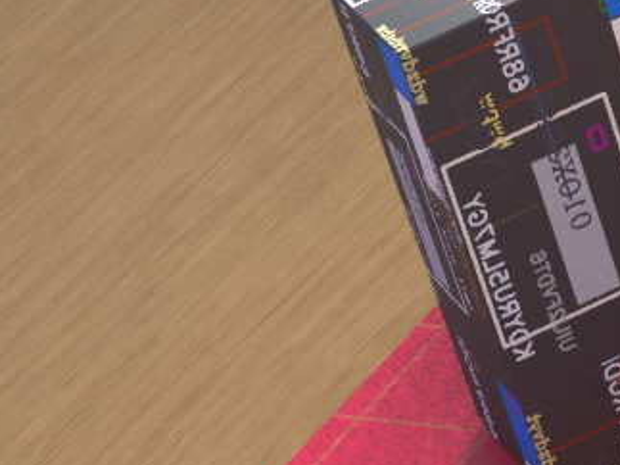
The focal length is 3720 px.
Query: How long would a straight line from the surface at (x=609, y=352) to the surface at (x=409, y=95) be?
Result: The direct distance between the surface at (x=609, y=352) and the surface at (x=409, y=95) works out to 112 mm.
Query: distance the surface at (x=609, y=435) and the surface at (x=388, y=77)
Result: The vector from the surface at (x=609, y=435) to the surface at (x=388, y=77) has a length of 136 mm.
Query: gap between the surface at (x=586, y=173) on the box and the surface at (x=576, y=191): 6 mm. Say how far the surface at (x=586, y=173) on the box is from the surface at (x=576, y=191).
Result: The 3D distance between the surface at (x=586, y=173) on the box and the surface at (x=576, y=191) comes to 6 mm.
